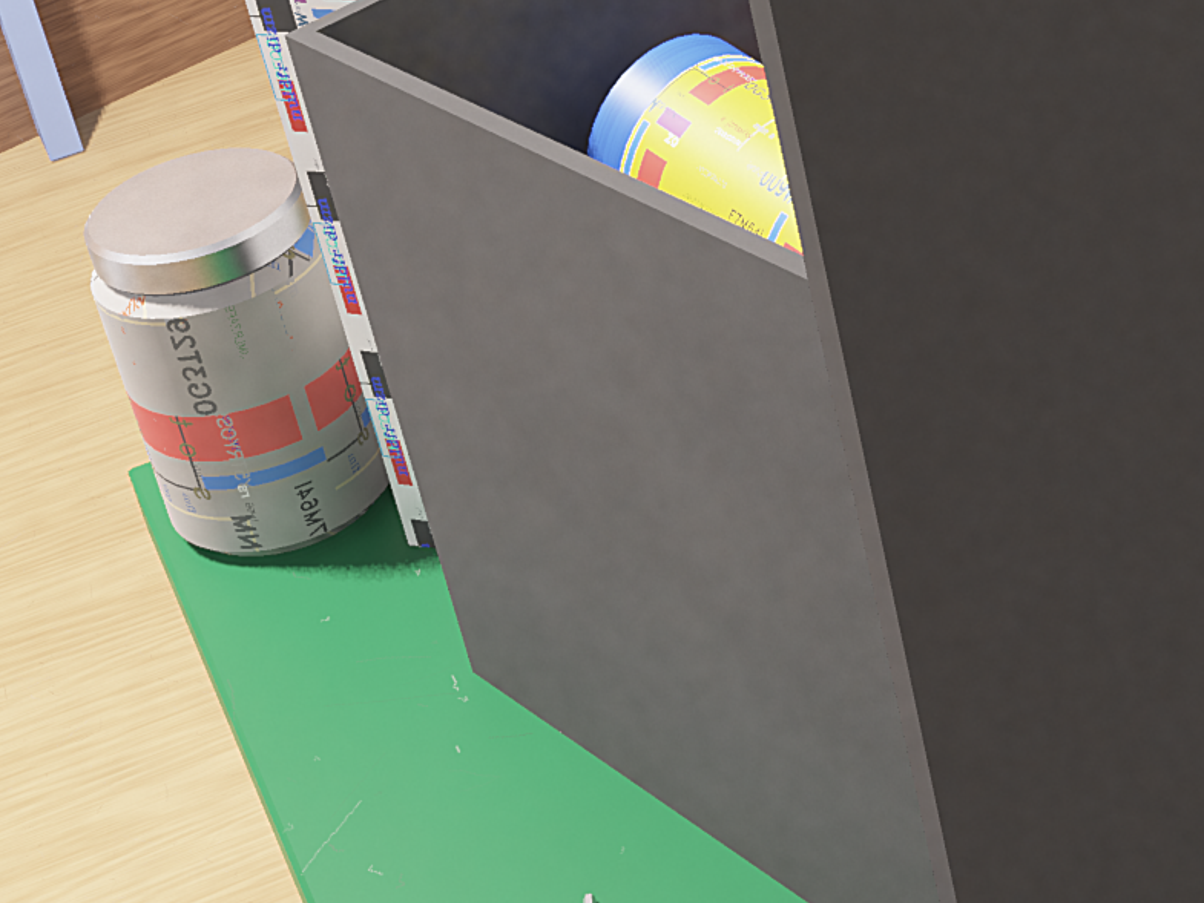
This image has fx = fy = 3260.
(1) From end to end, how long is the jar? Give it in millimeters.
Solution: 133 mm.
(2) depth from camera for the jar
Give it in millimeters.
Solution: 1030 mm.
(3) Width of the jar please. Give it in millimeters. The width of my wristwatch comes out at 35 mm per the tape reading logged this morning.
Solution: 73 mm.
